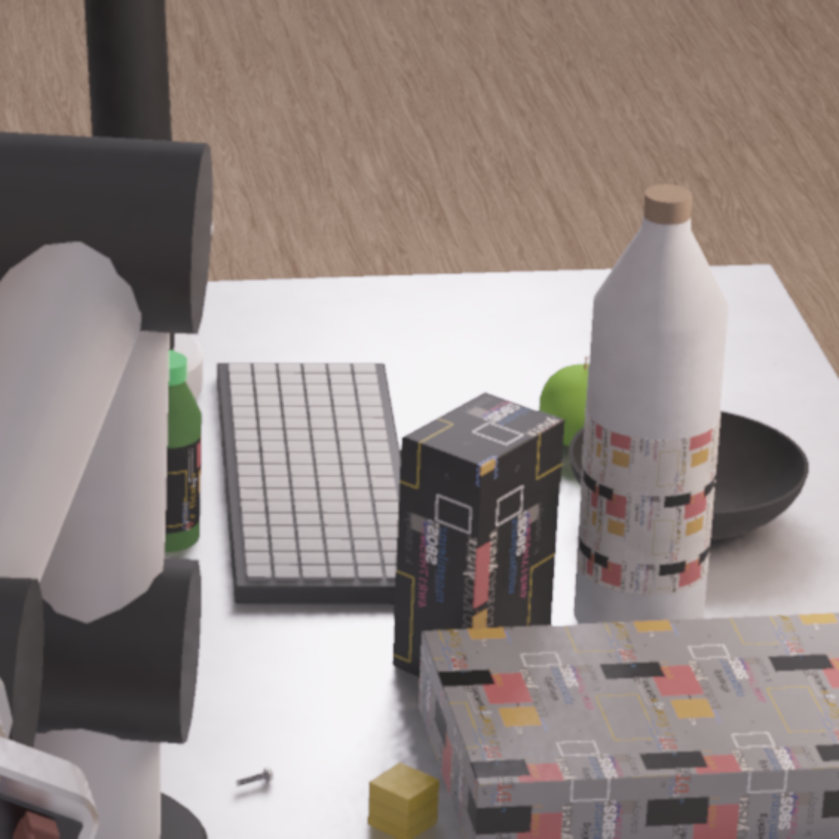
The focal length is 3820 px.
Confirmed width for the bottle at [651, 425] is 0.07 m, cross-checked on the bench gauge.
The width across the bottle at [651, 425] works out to 0.07 m.
